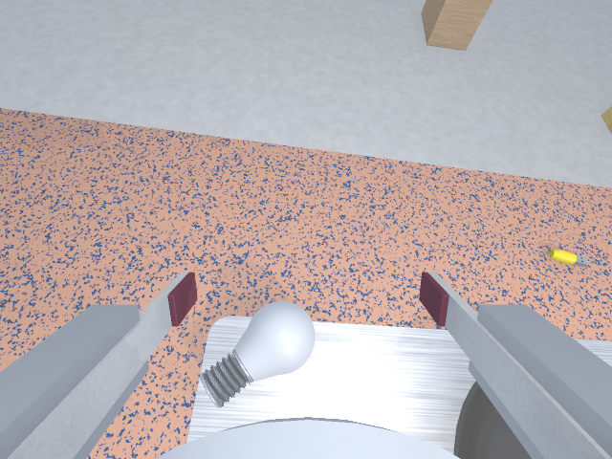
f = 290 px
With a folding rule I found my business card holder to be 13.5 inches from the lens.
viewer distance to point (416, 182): 12.6 inches
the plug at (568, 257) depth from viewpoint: 10.9 inches
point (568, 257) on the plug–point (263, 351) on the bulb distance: 11.6 inches
